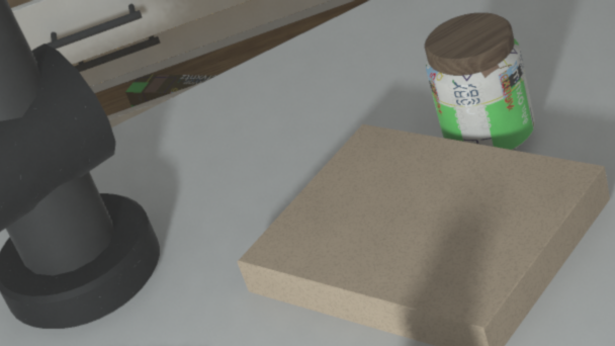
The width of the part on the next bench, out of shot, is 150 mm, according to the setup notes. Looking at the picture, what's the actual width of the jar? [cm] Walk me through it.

Distance from the camera: about 99.6 cm
Endpoints: (432, 93), (525, 75)
Size in the image = sqrt((525 - 432)^2 + (93 - 75)^2) = 95 px
Focal length: about 1330 px
Real size = distance from the camera * size in the image / focal length = 99.6 * 95 / 1330 = 7.1 cm
